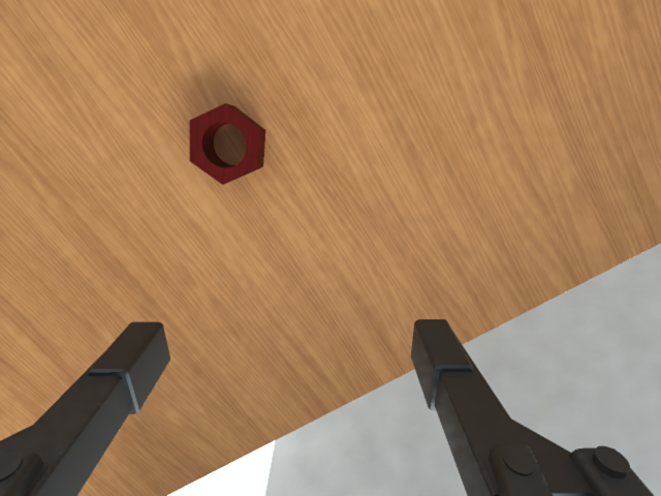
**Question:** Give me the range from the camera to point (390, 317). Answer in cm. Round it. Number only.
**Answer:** 25

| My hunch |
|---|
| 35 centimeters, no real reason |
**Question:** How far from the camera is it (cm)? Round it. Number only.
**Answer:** 25

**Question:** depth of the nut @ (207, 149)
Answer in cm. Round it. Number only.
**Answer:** 20

